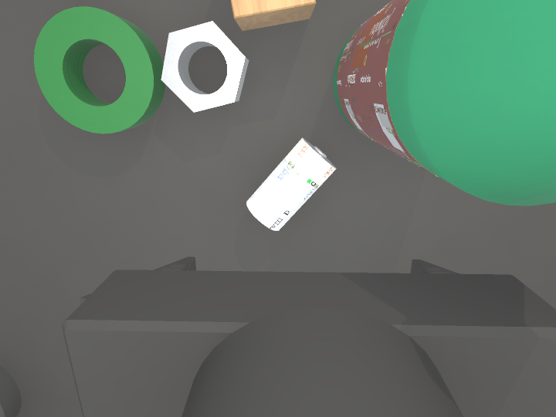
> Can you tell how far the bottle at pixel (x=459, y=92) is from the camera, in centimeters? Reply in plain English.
Seen from the camera, the bottle at pixel (x=459, y=92) lies at a depth of 7cm.
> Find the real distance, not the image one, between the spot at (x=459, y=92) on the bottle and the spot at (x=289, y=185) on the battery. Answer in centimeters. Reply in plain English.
From the spot at (x=459, y=92) on the bottle to the spot at (x=289, y=185) on the battery it is 12.1cm.
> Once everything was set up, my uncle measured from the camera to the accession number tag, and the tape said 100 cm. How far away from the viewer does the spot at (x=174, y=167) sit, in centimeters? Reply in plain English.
The camera sees the spot at (x=174, y=167) at a depth of 21cm.
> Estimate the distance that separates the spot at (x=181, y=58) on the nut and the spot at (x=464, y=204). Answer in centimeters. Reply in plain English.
Measured in 3D, the distance from the spot at (x=181, y=58) on the nut to the spot at (x=464, y=204) is 18.7cm.
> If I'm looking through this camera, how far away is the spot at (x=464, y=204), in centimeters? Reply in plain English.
Seen from the camera, the spot at (x=464, y=204) lies at a depth of 21.6cm.
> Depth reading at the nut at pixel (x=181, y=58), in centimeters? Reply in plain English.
Seen from the camera, the nut at pixel (x=181, y=58) lies at a depth of 17.5cm.
